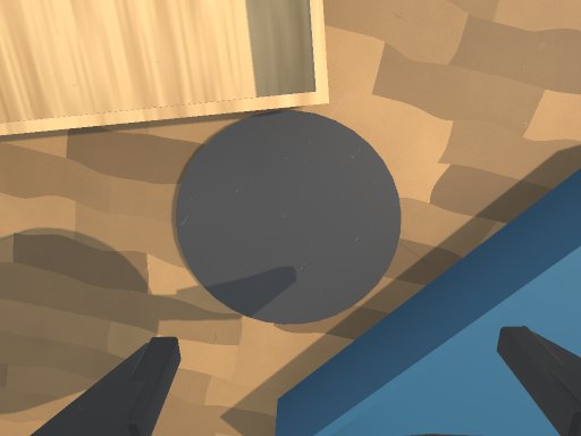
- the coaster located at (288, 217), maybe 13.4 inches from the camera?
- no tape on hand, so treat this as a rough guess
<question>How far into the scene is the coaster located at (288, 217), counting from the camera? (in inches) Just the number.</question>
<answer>6.9</answer>
